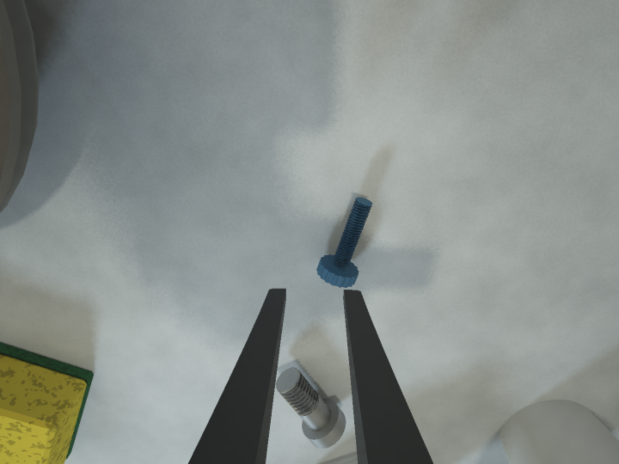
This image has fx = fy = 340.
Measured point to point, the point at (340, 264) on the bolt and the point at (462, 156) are 7.1 centimetres apart.
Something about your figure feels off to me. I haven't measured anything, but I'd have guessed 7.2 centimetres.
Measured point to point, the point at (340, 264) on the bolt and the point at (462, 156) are 7.1 centimetres apart.
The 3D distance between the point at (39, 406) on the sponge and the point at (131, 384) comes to 4.4 centimetres.
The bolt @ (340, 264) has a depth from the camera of 15.5 centimetres.
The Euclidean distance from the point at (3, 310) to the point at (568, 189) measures 29 centimetres.
